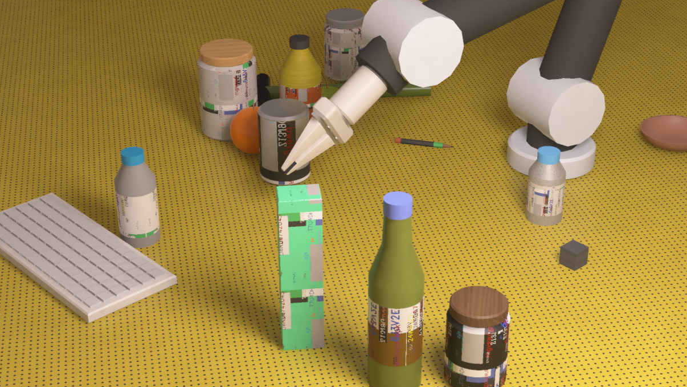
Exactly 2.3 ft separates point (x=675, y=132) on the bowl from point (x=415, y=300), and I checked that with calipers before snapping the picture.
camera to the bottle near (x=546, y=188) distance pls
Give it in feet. 4.8
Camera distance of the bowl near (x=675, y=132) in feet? 5.6
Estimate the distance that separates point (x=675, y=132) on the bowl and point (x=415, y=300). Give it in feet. 2.3
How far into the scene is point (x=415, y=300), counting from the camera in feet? 3.8
